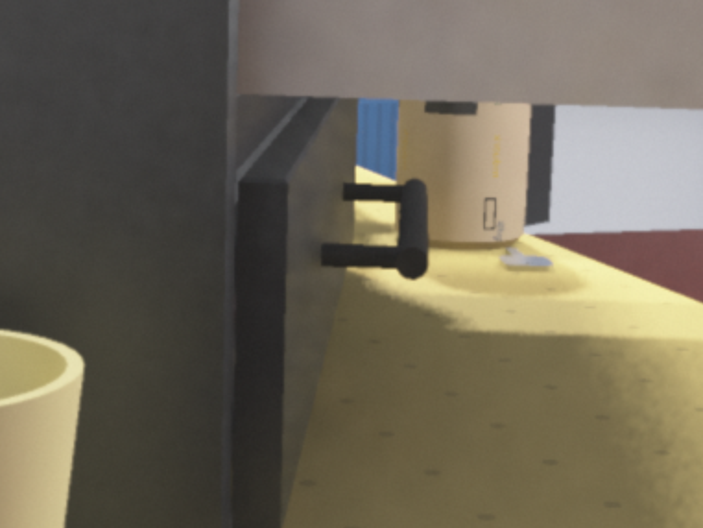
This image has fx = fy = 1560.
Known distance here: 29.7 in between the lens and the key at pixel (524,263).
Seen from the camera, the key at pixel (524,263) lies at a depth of 29.7 in.
